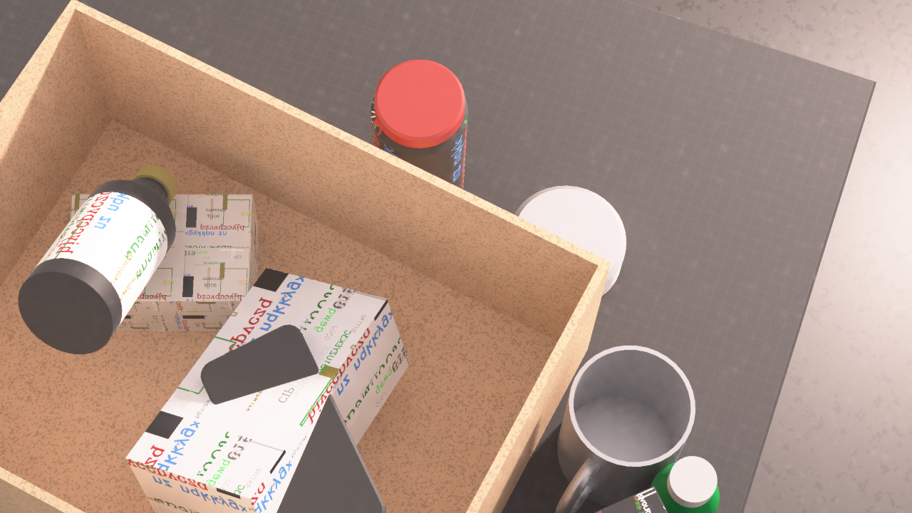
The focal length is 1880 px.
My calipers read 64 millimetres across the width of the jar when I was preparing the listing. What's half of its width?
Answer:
32 millimetres
